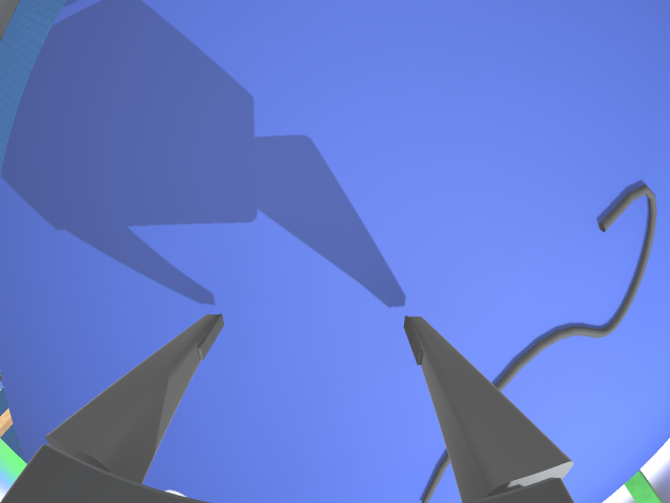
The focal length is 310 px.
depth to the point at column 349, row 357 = 0.143 meters
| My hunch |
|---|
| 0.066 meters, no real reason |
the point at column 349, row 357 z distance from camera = 0.143 meters
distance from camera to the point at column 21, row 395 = 0.173 meters
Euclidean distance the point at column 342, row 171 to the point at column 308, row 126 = 0.022 meters
